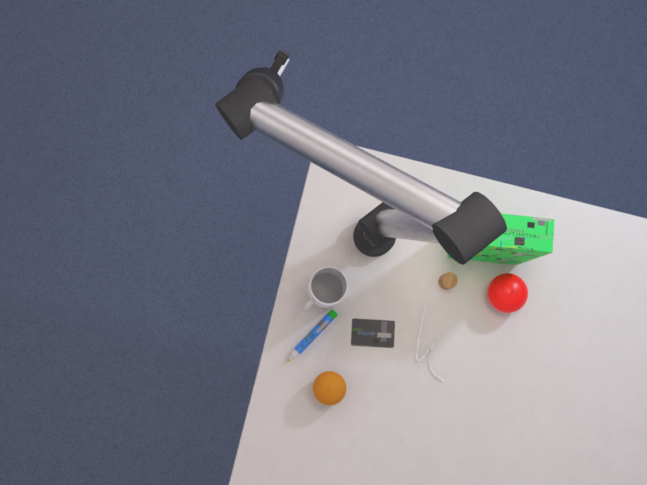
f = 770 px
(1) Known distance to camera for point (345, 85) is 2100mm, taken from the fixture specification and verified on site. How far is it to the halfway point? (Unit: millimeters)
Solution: 1050mm
